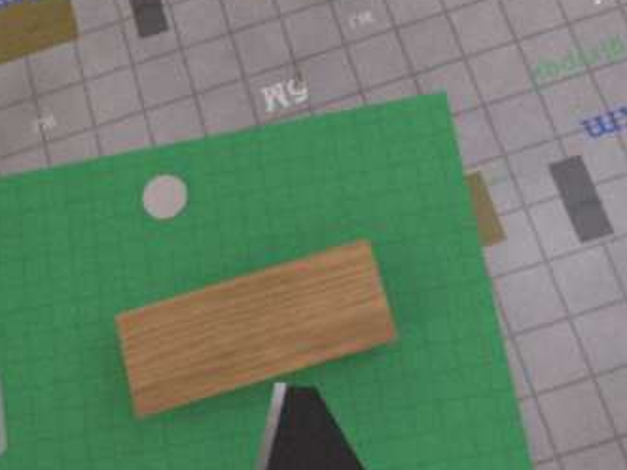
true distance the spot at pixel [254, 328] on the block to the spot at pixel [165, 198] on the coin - 9 cm
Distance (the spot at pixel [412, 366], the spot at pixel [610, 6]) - 21 cm
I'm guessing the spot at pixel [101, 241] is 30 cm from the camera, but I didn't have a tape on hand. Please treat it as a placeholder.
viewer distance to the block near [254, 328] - 23 cm
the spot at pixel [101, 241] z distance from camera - 28 cm
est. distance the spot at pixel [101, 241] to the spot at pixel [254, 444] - 13 cm
